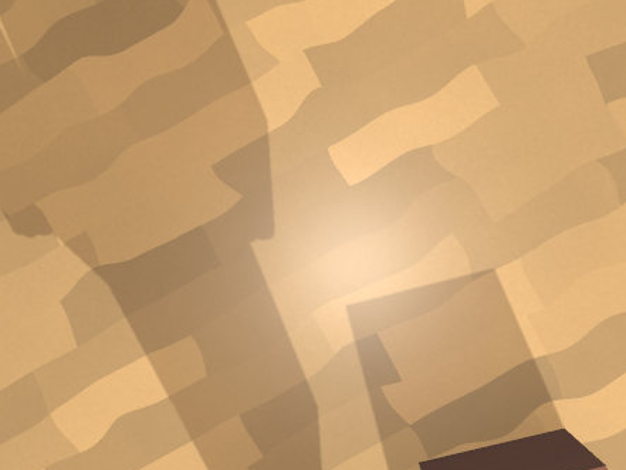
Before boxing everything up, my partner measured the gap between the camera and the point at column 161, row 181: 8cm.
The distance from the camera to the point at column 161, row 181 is 8cm.
